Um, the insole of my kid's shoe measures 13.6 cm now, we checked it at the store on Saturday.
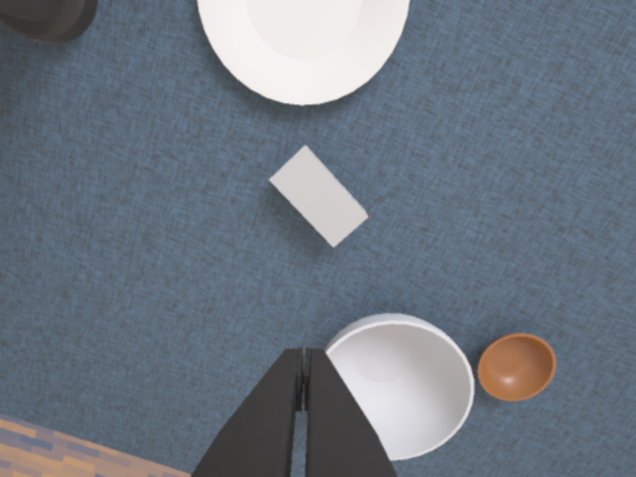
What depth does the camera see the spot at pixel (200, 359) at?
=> Approximately 41.4 cm.
